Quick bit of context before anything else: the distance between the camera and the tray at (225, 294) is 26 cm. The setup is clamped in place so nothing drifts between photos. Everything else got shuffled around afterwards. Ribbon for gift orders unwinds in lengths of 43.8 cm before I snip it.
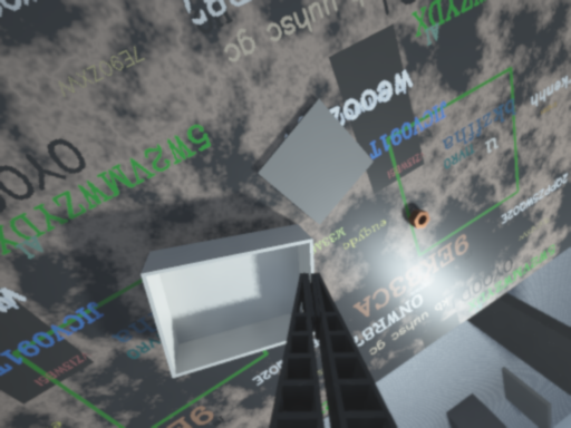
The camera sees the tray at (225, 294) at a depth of 26 cm.
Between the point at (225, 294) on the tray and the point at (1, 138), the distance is 20.7 cm.
